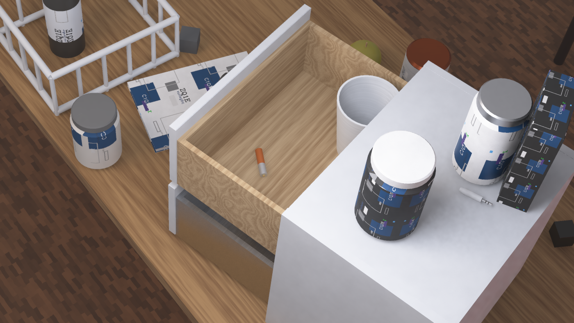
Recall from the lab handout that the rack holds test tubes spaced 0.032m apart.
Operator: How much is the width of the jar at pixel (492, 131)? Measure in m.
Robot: 0.069m or so.
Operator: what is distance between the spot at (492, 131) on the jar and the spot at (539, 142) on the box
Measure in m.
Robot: Roughly 0.058m in a straight line.
